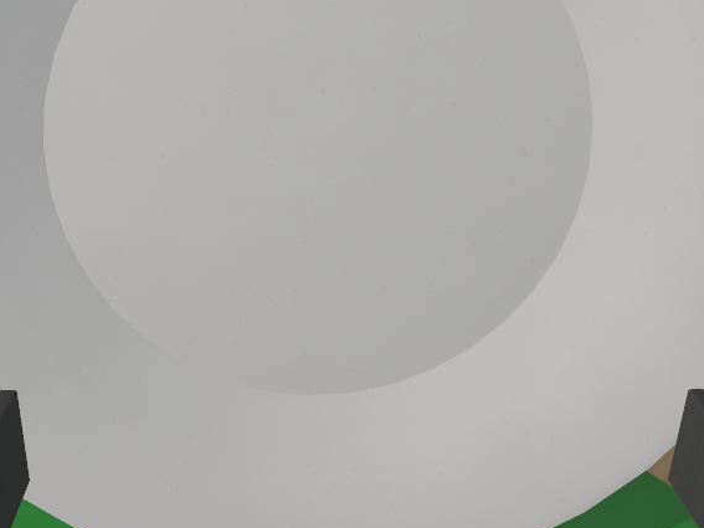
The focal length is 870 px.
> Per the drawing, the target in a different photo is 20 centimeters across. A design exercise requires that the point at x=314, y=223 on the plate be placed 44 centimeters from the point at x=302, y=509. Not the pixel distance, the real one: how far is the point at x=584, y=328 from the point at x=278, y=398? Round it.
8 centimeters
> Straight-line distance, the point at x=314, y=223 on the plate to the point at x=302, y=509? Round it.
8 centimeters
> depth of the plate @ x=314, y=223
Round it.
22 centimeters
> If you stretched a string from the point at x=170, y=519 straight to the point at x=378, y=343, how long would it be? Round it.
7 centimeters
